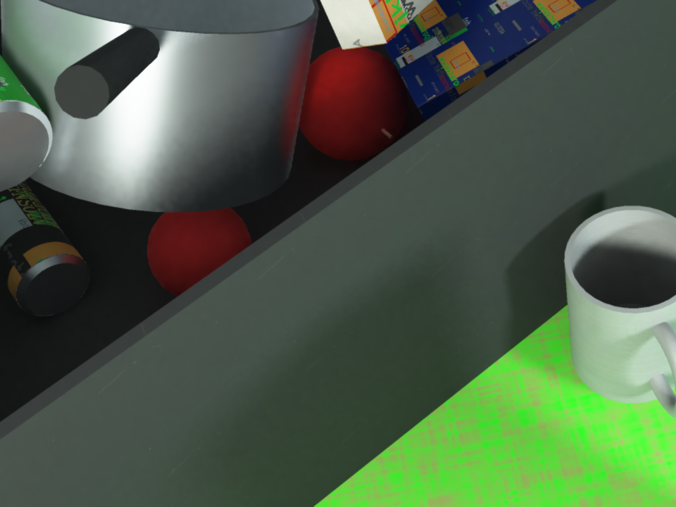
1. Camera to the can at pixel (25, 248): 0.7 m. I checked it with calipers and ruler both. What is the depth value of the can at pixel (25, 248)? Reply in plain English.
The camera sees the can at pixel (25, 248) at a depth of 0.7 m.
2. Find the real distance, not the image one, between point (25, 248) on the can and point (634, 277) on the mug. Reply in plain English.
A string stretched from point (25, 248) on the can to point (634, 277) on the mug would measure 0.403 m.
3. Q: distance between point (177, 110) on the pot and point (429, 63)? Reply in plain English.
In the real scene, point (177, 110) on the pot and point (429, 63) are separated by 0.16 m, point to point.
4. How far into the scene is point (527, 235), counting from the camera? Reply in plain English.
Point (527, 235) is at a depth of 0.562 m.
